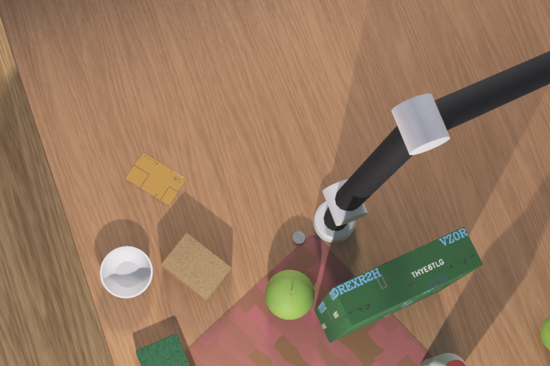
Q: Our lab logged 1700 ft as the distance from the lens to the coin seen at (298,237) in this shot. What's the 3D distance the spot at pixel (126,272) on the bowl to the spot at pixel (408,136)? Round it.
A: About 2 ft
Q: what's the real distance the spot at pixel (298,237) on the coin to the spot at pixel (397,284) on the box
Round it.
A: About 1 ft
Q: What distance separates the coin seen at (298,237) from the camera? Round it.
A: It looks closer to 6 ft, so I'd double-check that 1700 ft.
